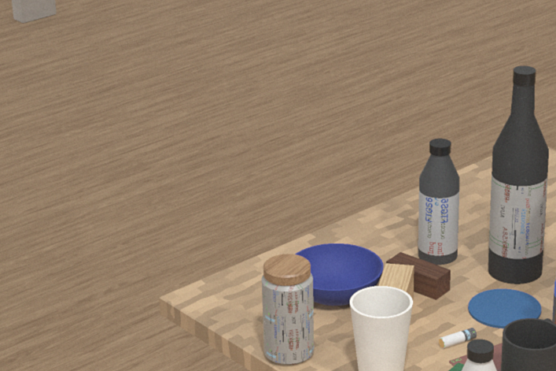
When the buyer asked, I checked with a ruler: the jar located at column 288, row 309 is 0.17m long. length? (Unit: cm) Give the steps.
Real span = 17.0 cm (given)
There's nothing to calculate: the length is 17.0 cm.
